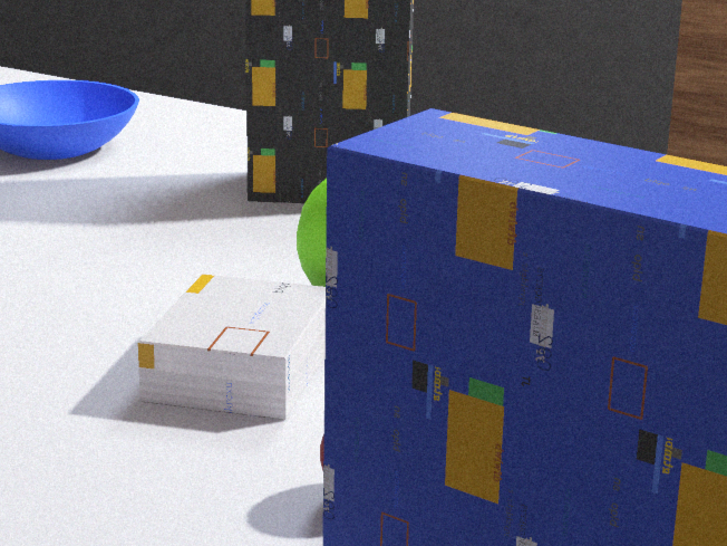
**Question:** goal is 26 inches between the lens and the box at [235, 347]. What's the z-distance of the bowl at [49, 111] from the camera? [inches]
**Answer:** 43

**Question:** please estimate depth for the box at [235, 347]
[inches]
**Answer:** 26.5

